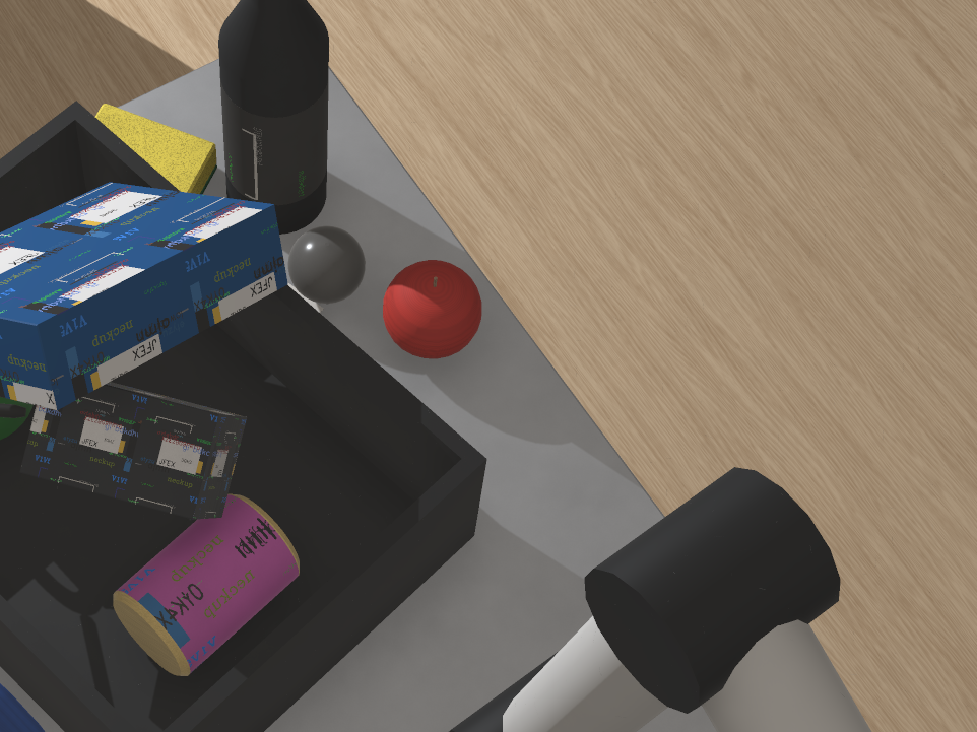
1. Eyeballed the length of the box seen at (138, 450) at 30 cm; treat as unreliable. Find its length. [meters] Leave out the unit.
0.13
